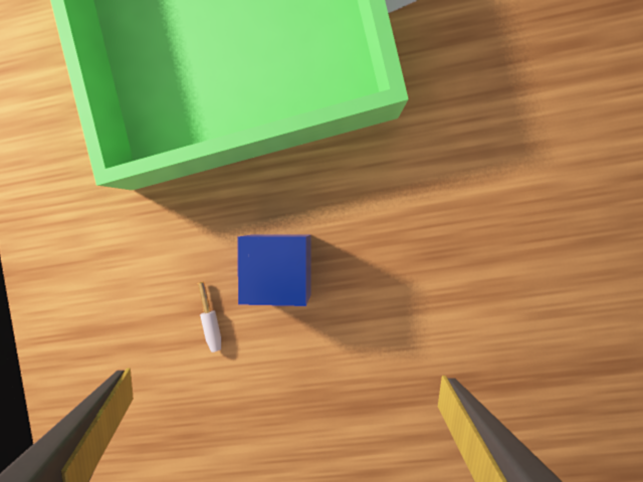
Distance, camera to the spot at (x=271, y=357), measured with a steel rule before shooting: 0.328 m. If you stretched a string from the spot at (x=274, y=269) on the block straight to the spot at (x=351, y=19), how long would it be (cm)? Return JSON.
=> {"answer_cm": 18.3}
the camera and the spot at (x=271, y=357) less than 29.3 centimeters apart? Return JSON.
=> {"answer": false}
